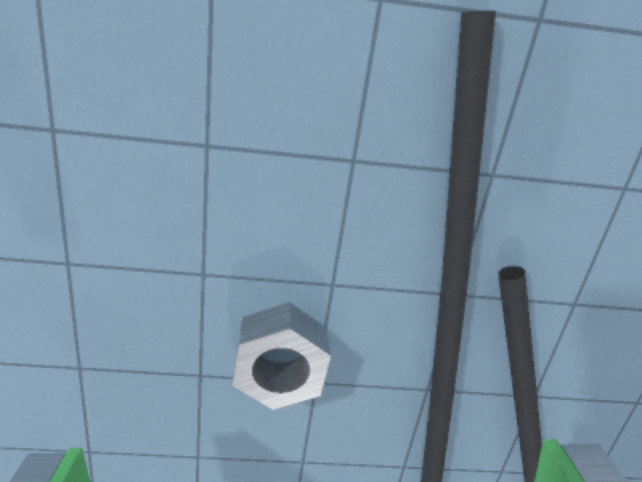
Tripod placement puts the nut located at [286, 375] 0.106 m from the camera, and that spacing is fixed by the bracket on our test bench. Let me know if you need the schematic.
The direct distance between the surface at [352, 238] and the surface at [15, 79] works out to 0.063 m.
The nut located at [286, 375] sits 0.106 m from the camera.
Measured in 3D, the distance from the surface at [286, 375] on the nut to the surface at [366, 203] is 0.041 m.
